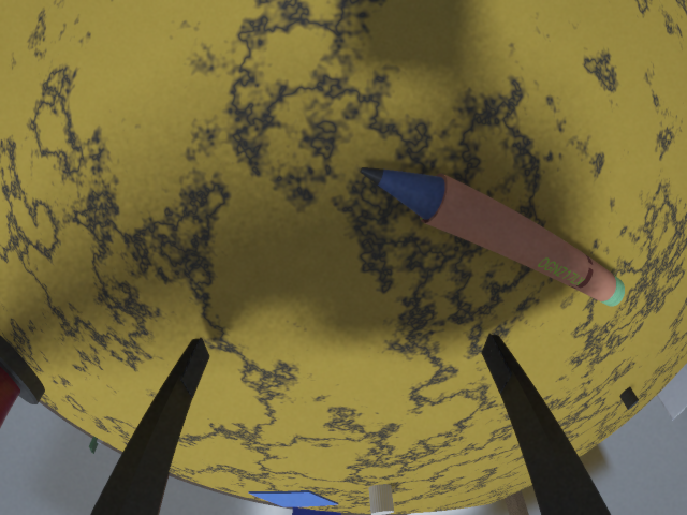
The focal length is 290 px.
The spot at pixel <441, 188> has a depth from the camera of 69 mm.
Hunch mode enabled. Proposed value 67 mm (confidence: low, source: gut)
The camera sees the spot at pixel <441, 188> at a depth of 69 mm.
